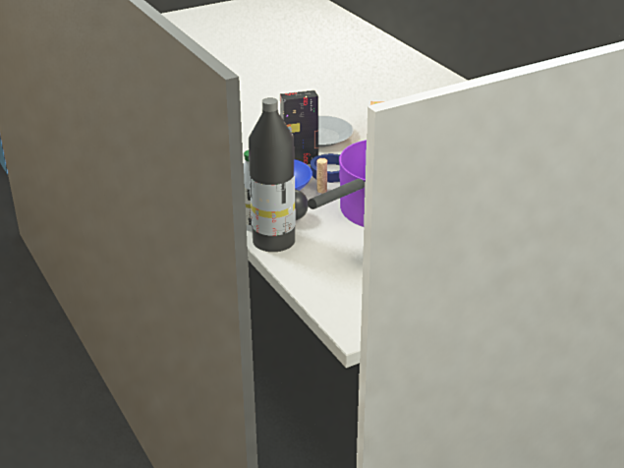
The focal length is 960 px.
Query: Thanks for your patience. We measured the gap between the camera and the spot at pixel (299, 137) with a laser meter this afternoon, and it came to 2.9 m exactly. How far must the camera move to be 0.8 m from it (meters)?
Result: 2.1 m
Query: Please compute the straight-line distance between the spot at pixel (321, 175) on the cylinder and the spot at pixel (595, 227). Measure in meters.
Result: about 0.8 m
